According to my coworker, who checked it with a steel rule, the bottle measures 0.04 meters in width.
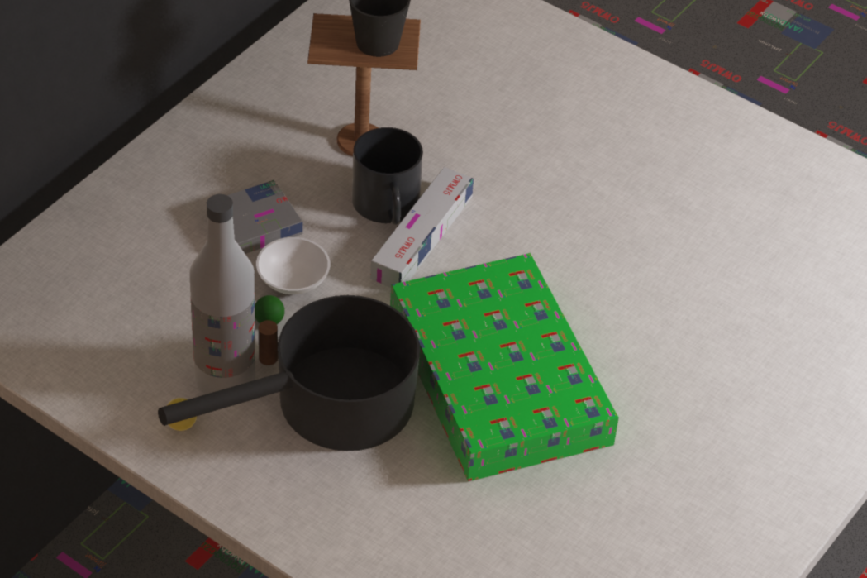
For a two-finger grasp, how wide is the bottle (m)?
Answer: 0.04 meters wide.
